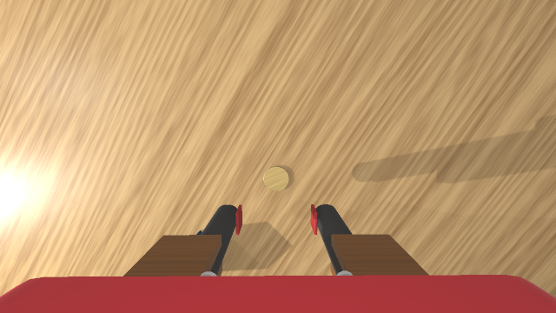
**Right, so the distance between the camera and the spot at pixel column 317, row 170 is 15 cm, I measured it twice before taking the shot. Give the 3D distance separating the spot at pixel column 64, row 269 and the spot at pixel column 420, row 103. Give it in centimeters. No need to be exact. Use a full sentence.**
The segment joining the spot at pixel column 64, row 269 and the spot at pixel column 420, row 103 has a length of 24 cm.

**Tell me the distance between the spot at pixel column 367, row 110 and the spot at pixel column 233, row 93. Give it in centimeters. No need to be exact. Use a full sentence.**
In the real scene, the spot at pixel column 367, row 110 and the spot at pixel column 233, row 93 are separated by 8 cm, point to point.

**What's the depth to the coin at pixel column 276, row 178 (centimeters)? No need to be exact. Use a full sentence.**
The camera is separated from the coin at pixel column 276, row 178 by 15 cm.

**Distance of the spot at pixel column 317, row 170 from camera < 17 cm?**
Yes

